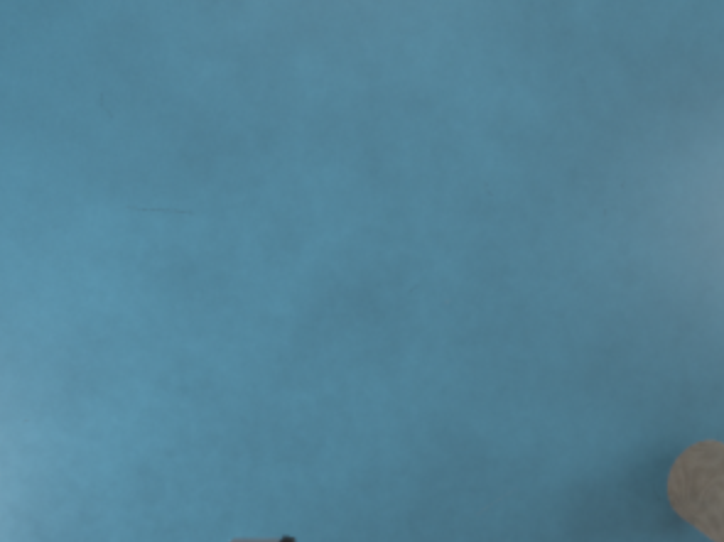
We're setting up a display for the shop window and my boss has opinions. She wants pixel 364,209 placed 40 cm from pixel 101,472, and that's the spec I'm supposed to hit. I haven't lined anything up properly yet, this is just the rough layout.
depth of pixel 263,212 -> Depth: 30 cm.
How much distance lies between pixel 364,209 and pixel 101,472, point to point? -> Roughly 14.2 cm.
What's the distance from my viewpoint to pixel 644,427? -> It's roughly 34.3 cm from the lens.
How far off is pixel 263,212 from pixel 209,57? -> roughly 6.1 cm
